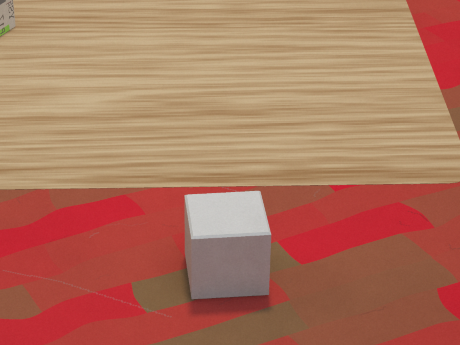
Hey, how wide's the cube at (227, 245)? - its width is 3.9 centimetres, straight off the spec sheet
3.9 centimetres
